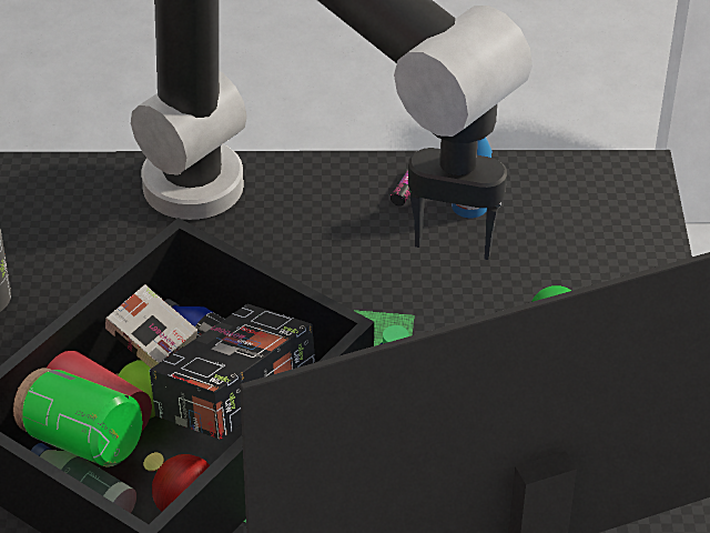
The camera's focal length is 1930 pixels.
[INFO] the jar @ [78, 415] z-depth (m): 2.1
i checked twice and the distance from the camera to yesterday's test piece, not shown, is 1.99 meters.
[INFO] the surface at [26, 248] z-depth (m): 2.52
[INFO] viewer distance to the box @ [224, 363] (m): 2.15
